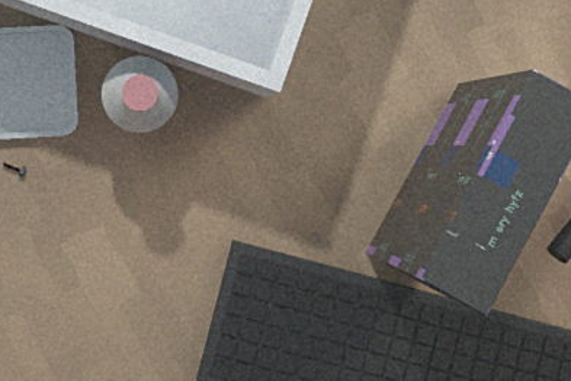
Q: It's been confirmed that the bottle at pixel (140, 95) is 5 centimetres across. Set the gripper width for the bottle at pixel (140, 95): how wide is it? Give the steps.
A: Physical span = 5.0 cm (as stated)
So the width is 5.0 cm.
